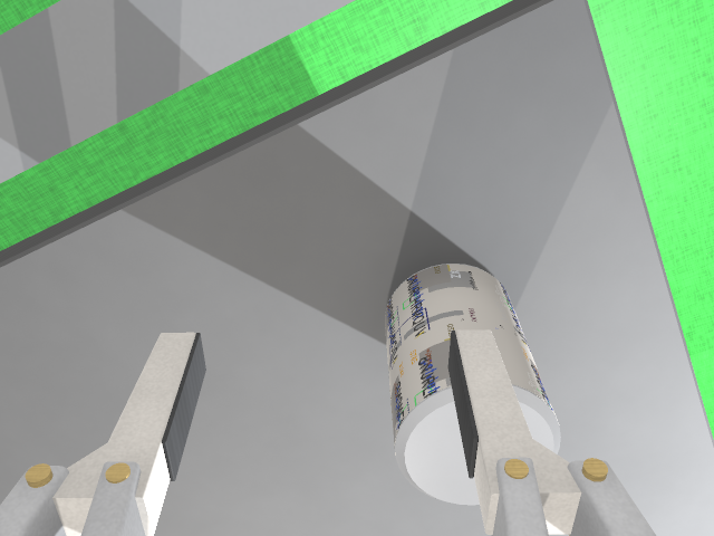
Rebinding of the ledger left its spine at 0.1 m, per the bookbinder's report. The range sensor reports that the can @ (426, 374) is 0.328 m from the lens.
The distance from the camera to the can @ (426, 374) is 0.328 m.
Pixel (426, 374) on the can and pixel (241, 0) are 0.241 m apart.
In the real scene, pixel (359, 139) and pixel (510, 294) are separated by 0.142 m, point to point.
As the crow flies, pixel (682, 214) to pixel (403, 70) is 1.022 m.
